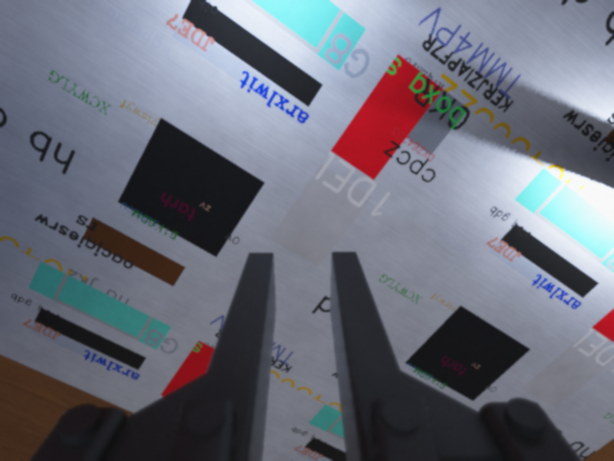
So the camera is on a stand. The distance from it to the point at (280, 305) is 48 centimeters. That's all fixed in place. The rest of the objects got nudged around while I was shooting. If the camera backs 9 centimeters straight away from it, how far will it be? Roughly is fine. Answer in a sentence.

That would be 57 centimeters.

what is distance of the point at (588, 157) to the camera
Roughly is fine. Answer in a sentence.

It's 41 centimeters away.

